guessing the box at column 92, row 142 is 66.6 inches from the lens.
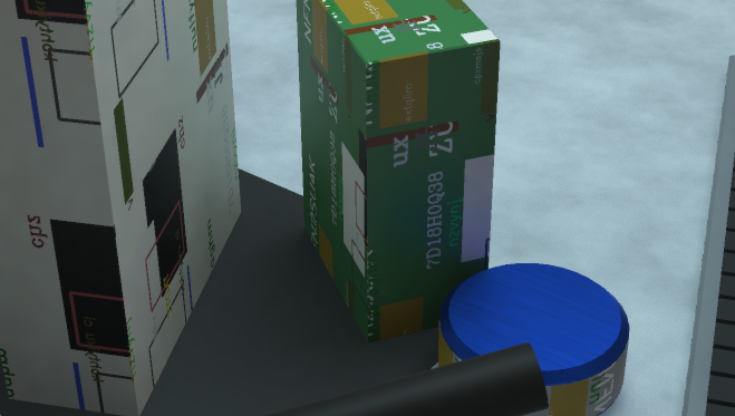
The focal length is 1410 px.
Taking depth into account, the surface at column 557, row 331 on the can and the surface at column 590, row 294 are 1.3 inches apart.
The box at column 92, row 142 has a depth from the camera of 21.7 inches.
